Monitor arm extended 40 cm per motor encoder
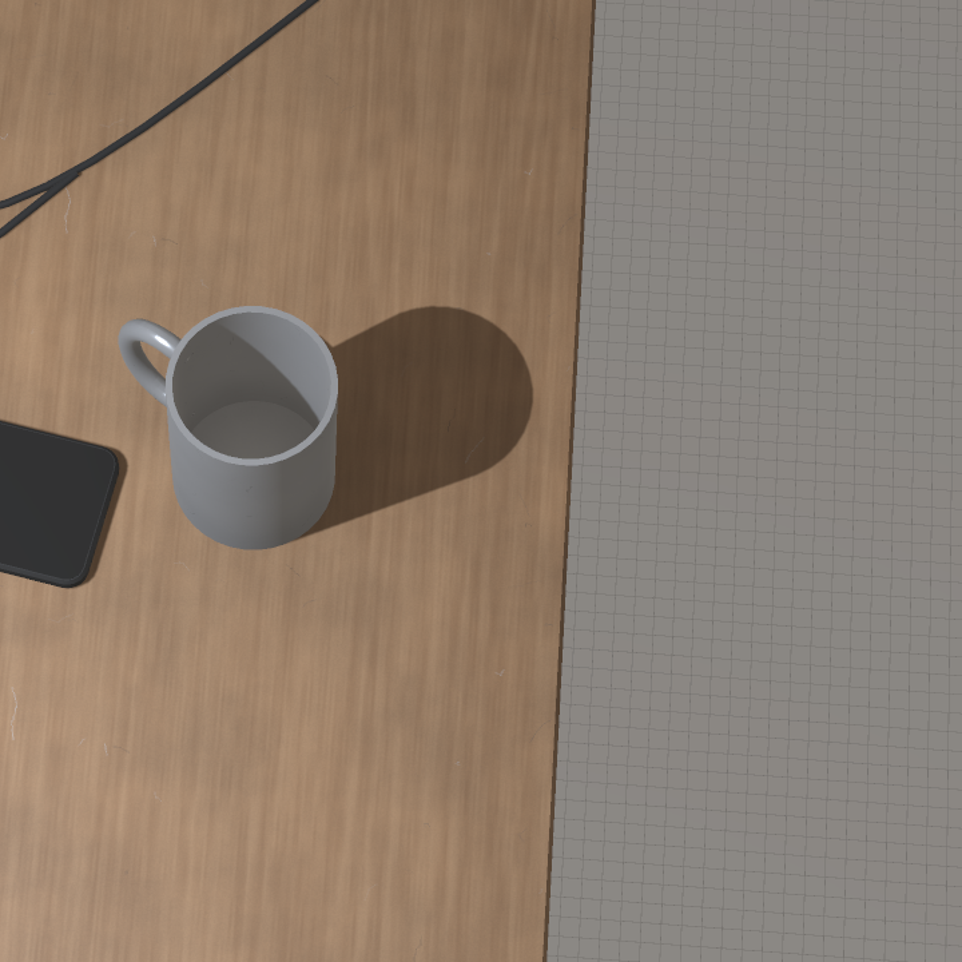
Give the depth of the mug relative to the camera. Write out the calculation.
Physical size ~ 8.1 cm
Edges: (169, 446), (337, 382)
Size in the image = sqrt((337 - 169)**2 + (446 - 382)**2) = 180 px
Focal length ~ 3730 px
Depth = focal length * physical size / size in the image = 3730 * 8.1 / 180 = 167.8 cm
